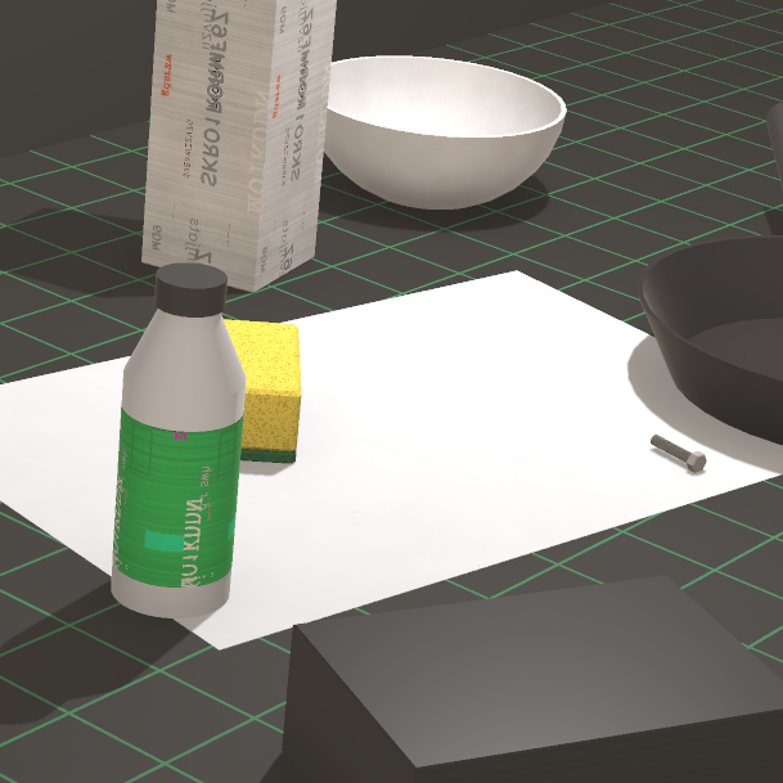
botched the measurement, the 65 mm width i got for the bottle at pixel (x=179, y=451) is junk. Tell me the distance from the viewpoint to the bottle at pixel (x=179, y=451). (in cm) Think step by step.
True span ≈ 5.1 cm
Edges: (120, 436), (240, 444)
Apparent span = √((240 − 120)² + (444 − 436)²) = 120 px
Focal length ≈ 2790 px
Depth = focal length × true span / apparent span = 2790 × 5.1 / 120 = 118.6 cm
